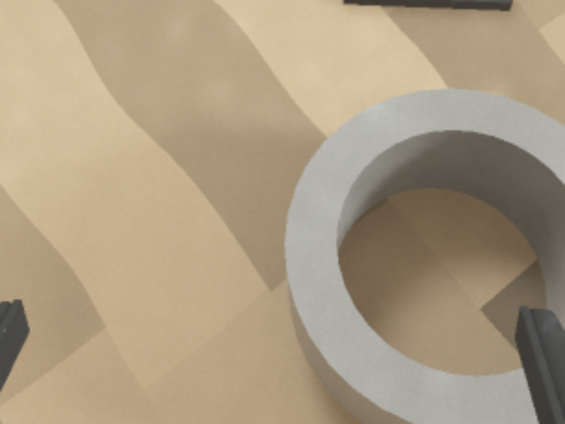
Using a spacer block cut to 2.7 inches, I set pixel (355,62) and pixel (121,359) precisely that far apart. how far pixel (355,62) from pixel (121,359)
I get 2.7 inches.
